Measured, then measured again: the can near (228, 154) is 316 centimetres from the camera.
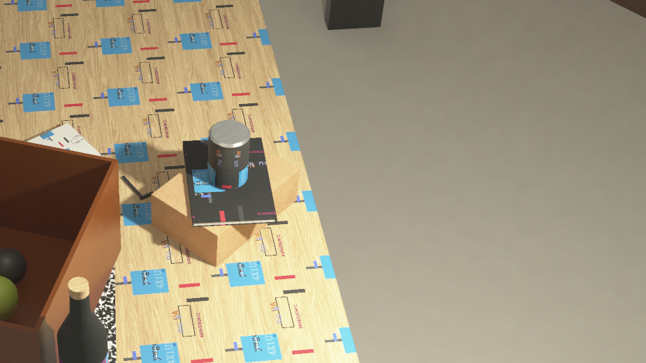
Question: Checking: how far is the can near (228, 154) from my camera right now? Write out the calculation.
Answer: Depth: about 316.0 cm, as given
No estimate is needed, so the answer is 316.0 cm.
